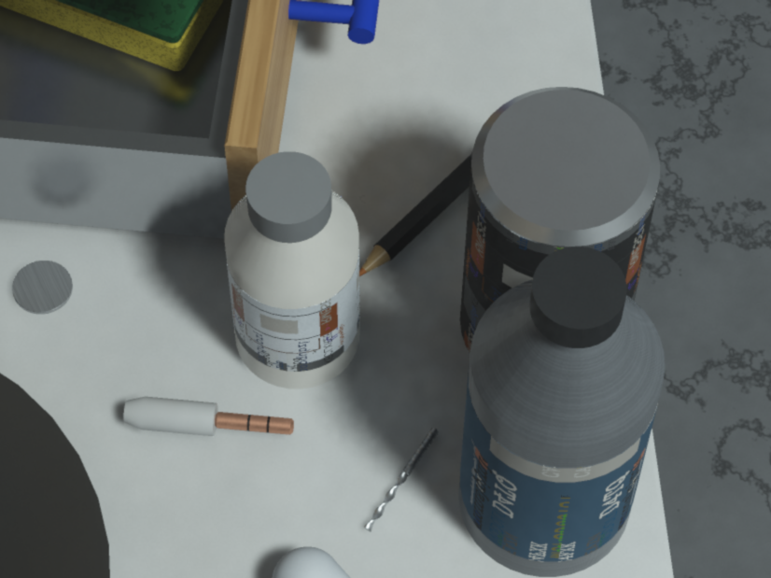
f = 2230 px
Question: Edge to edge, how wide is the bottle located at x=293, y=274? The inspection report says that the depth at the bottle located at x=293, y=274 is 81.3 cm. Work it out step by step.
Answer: Depth = 81.3 cm (as stated)
Opposite edges: (229, 276), (359, 263)
Size in pixels = sqrt((359 - 229)^2 + (276 - 263)^2) = 131 px
Actual size = depth * size in pixels / focal length = 81.3 * 131 / 2230 = 4.8 cm
